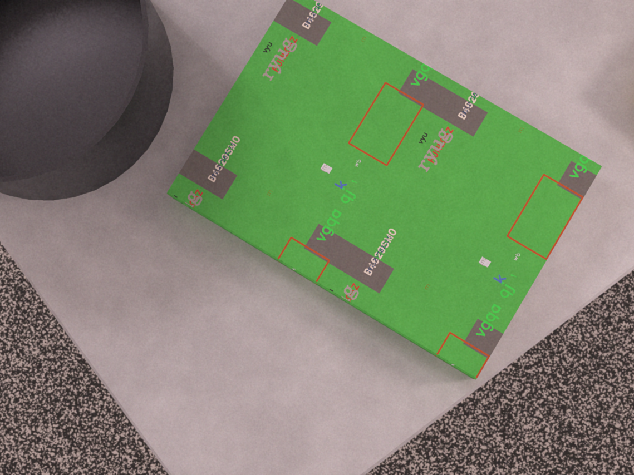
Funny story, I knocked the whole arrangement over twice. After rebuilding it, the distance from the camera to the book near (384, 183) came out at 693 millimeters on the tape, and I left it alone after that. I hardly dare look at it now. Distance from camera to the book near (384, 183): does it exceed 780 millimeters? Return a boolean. false
